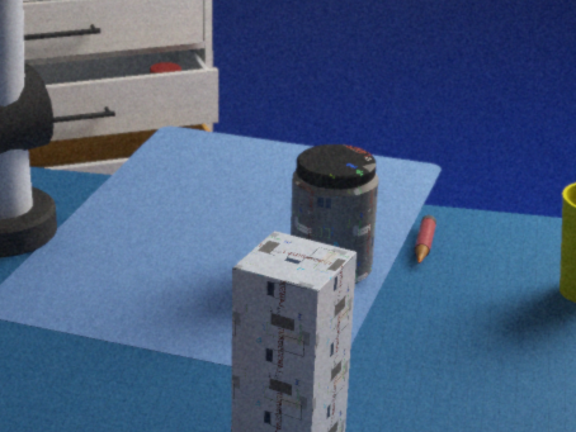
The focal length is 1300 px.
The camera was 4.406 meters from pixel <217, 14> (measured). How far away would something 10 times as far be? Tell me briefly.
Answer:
It works out to 44.06 meters.
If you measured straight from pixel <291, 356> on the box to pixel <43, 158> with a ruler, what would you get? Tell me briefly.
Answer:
1.769 meters
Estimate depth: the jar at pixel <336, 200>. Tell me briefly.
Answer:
1.281 meters from the camera.
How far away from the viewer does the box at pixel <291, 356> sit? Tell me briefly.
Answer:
That's 0.991 meters.
